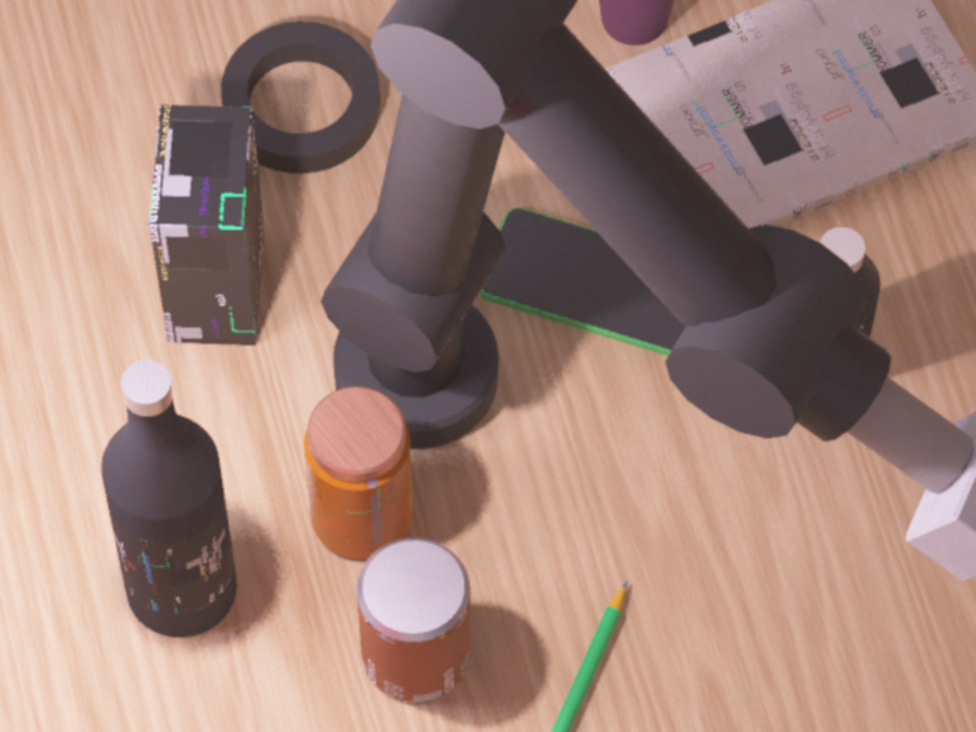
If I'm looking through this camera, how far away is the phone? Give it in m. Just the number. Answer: 2.57
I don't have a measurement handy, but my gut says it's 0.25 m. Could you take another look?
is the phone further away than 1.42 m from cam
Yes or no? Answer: Yes.
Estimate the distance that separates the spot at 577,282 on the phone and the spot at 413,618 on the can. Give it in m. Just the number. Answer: 0.34
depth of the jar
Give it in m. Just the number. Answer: 2.37
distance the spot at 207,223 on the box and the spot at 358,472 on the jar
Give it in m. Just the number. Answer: 0.2
